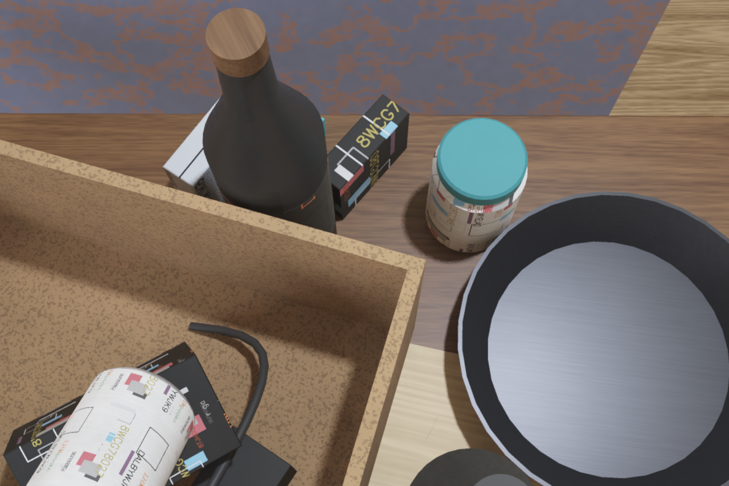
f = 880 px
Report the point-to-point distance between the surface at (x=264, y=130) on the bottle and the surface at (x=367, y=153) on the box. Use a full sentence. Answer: The straight-line distance between the surface at (x=264, y=130) on the bottle and the surface at (x=367, y=153) on the box is 186 millimeters.
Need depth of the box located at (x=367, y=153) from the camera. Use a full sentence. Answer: Along the camera's viewing axis, the box located at (x=367, y=153) is 676 millimeters out.
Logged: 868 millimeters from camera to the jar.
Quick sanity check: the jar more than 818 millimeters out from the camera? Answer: Yes.
